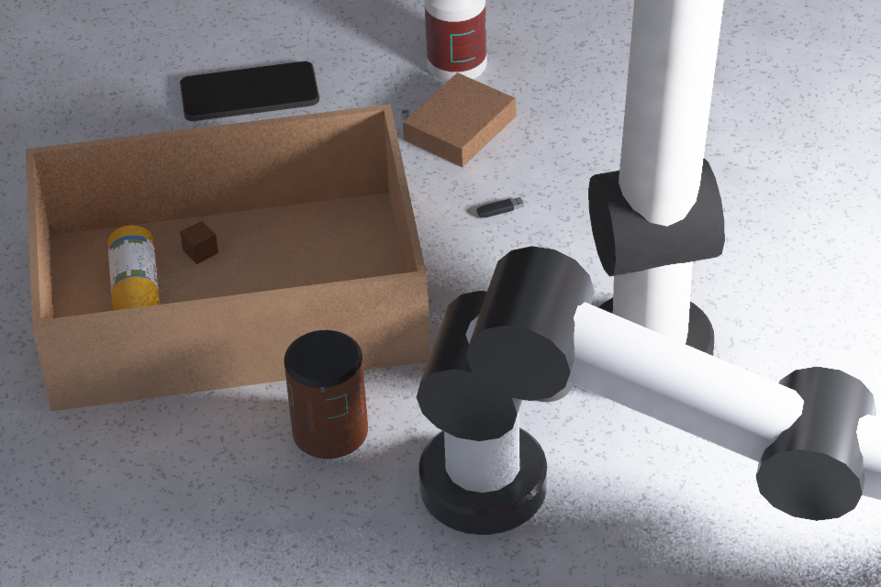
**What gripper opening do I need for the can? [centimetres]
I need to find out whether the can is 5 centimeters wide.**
Roughly 7 centimeters.

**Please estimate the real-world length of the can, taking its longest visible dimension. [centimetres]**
Roughly 13 centimeters.

